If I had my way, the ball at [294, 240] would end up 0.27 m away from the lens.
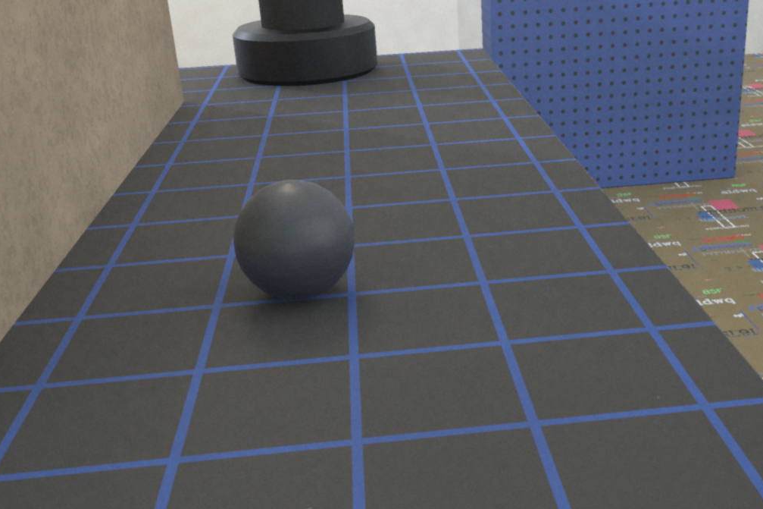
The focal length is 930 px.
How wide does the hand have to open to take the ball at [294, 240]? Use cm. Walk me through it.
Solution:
Distance ≈ 29.9 cm
Edges: (233, 239), (354, 239)
Apparent size = 354 - 233 = 121 px
Physical size = distance × apparent size / focal length = 29.9 × 121 / 930 = 3.9 cm
